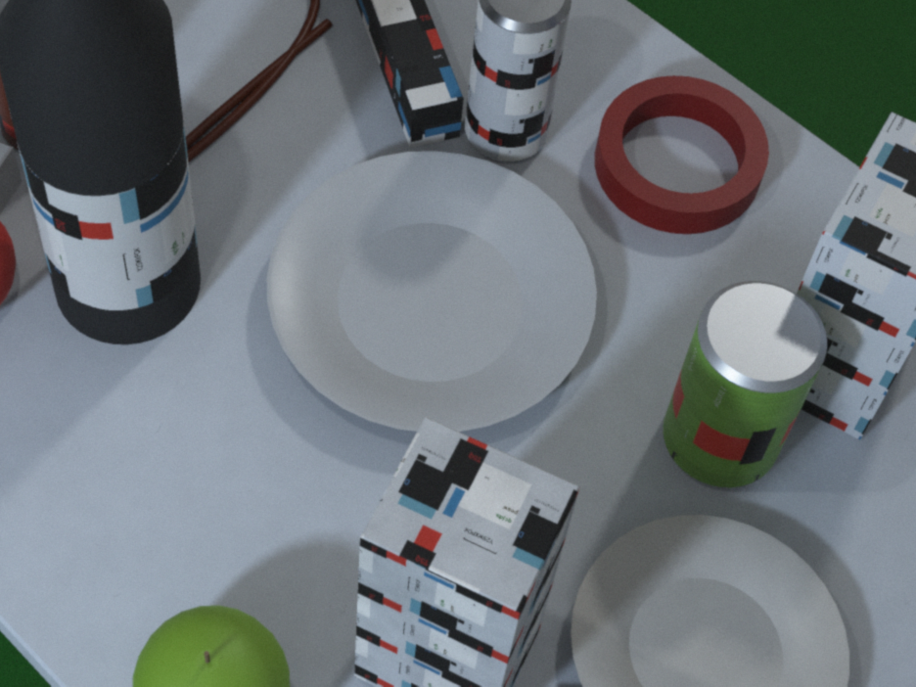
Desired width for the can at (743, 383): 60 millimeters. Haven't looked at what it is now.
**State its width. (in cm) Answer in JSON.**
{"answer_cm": 6.5}

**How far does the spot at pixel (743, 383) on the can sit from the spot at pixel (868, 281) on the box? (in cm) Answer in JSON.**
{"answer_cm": 8.3}

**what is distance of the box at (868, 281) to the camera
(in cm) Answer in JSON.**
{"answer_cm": 90.4}

